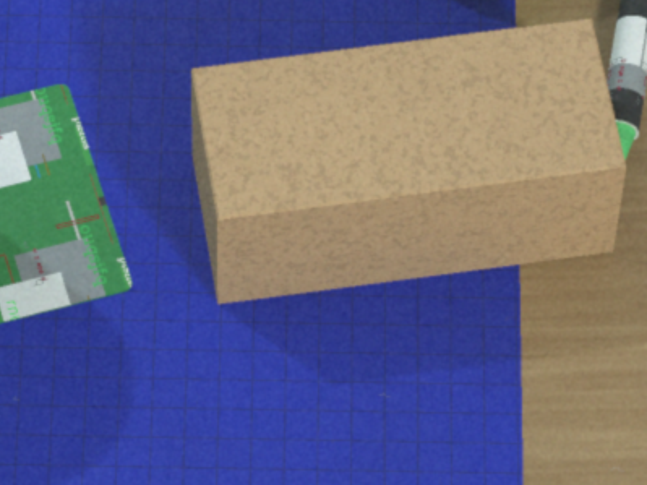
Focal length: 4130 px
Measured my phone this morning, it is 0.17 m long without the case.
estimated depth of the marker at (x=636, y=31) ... 1.44 m
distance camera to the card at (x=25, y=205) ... 1.41 m
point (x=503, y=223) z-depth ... 1.38 m
